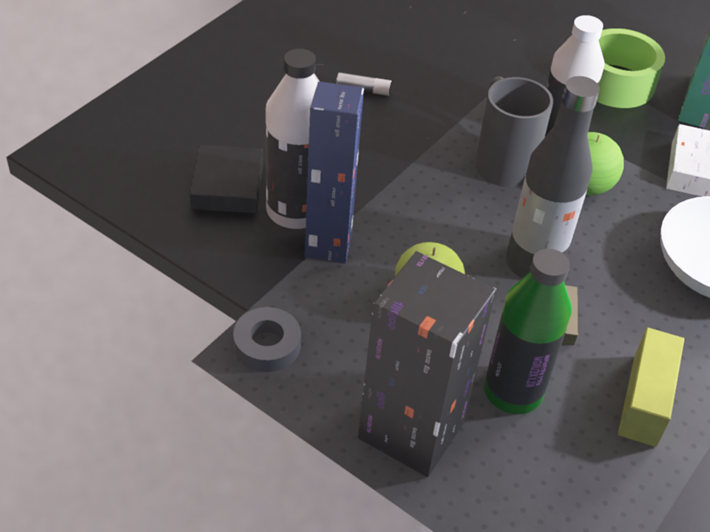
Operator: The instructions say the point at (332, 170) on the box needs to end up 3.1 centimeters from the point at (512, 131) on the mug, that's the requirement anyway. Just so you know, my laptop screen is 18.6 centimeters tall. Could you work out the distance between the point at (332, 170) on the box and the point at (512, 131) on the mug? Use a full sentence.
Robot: Between the point at (332, 170) on the box and the point at (512, 131) on the mug, the distance is 23.5 centimeters.
